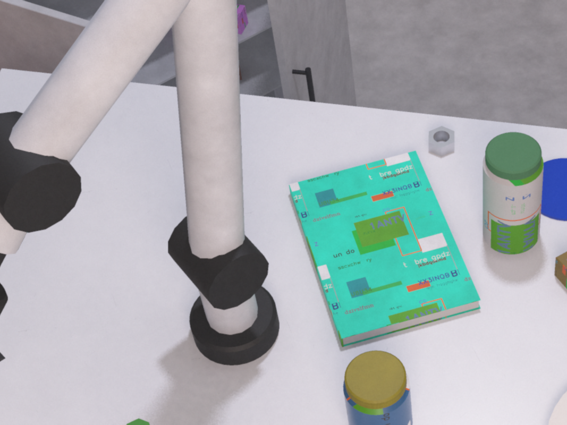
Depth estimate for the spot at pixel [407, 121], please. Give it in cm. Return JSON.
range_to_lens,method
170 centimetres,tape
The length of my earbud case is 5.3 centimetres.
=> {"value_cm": 170}
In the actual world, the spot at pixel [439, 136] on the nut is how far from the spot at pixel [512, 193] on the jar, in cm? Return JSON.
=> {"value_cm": 24}
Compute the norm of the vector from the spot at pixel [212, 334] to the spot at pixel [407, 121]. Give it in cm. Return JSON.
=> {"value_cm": 42.3}
